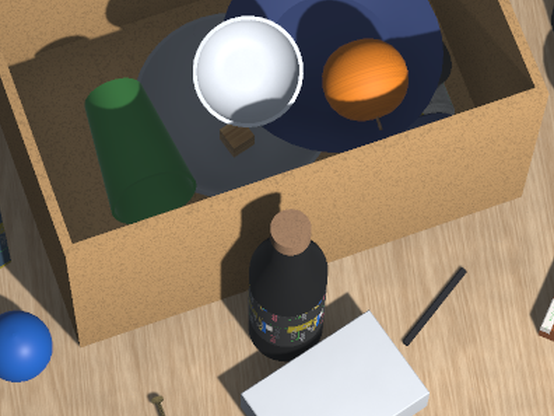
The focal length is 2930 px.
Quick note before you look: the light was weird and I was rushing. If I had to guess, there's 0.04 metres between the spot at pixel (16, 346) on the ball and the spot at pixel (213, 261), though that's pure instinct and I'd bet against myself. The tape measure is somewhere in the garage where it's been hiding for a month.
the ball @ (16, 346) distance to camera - 2.28 metres
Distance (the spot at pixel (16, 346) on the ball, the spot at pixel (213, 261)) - 0.17 metres
